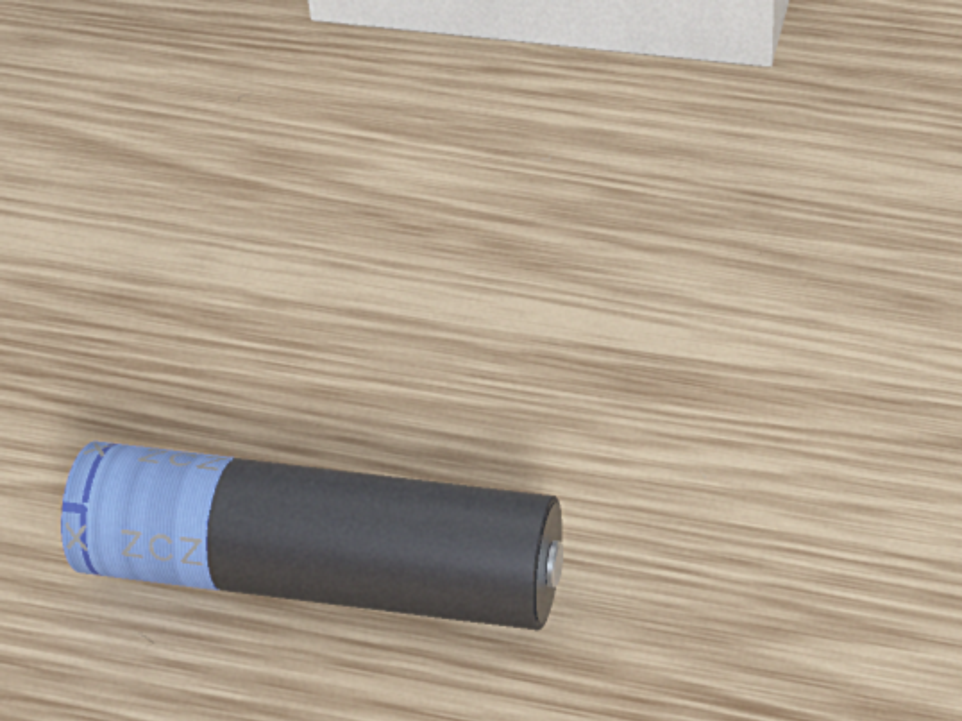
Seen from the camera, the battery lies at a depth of 29.1 centimeters.
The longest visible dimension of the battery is 6.7 centimeters.
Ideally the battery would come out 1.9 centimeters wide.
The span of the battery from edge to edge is 1.7 centimeters.
